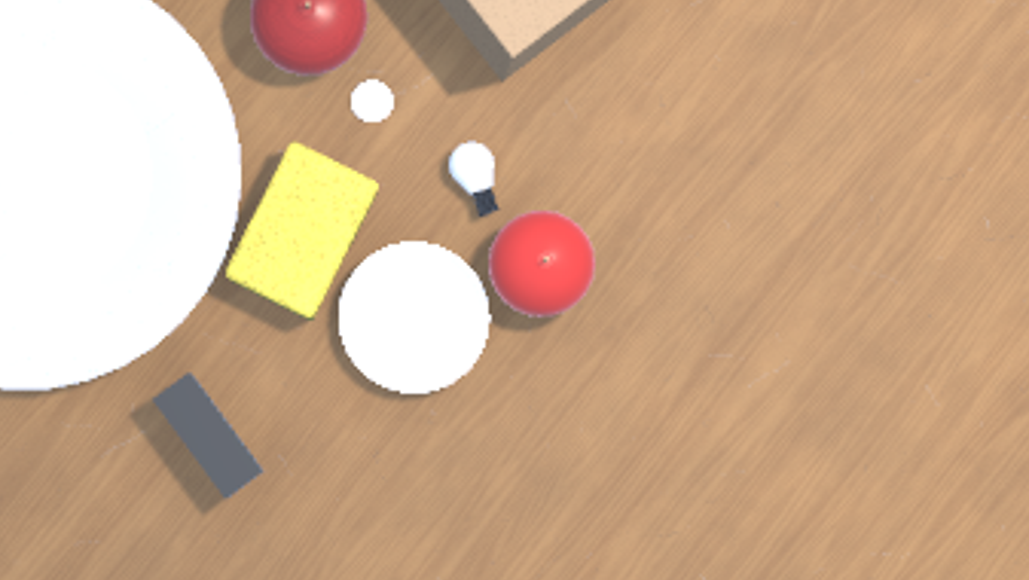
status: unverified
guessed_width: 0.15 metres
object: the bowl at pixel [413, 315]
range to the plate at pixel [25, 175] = 1.48 metres
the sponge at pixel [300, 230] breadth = 0.06 metres
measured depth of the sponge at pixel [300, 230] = 1.44 metres
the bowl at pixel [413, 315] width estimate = 0.09 metres
